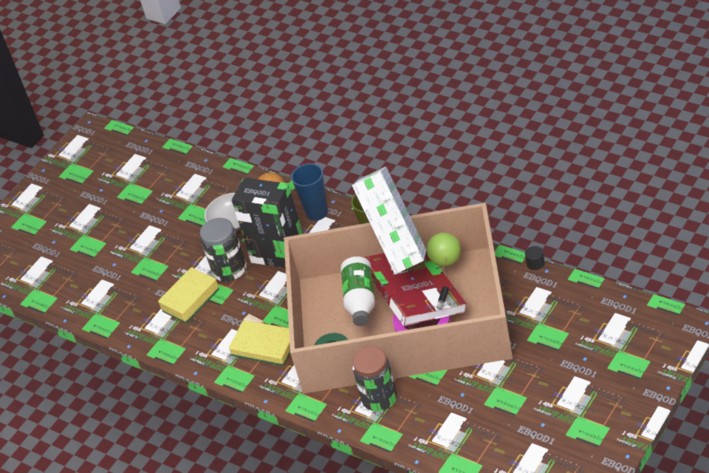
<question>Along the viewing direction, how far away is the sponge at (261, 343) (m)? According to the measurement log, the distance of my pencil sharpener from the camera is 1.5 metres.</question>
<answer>3.3 metres</answer>
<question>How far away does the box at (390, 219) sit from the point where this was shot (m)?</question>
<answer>3.1 metres</answer>
